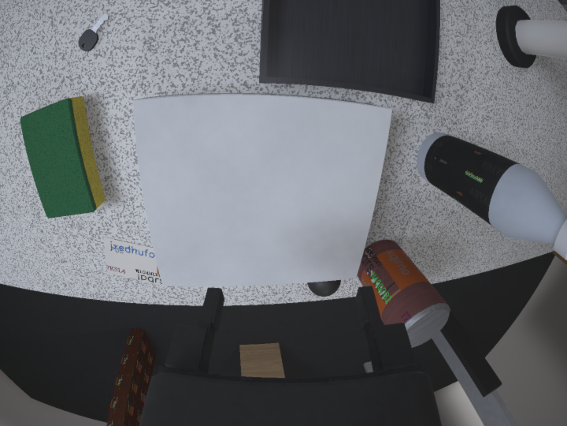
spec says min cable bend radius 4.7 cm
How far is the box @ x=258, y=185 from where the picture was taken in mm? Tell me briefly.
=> The distance between the lens and the box @ x=258, y=185 is 191mm.
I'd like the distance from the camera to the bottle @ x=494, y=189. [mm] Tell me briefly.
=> The bottle @ x=494, y=189 sits 158mm from the camera.
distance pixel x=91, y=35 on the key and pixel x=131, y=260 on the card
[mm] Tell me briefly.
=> The straight-line distance between pixel x=91, y=35 on the key and pixel x=131, y=260 on the card is 245mm.
